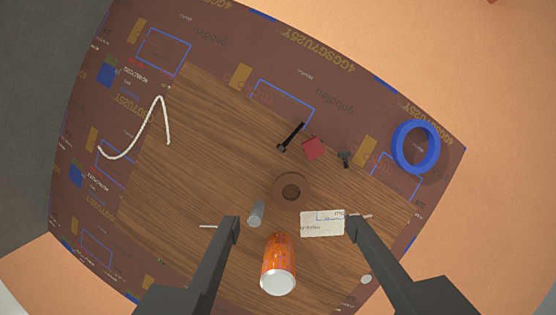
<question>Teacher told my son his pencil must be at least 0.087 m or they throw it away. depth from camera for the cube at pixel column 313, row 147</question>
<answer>approximately 0.393 m</answer>
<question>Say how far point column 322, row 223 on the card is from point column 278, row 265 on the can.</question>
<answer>approximately 0.144 m</answer>
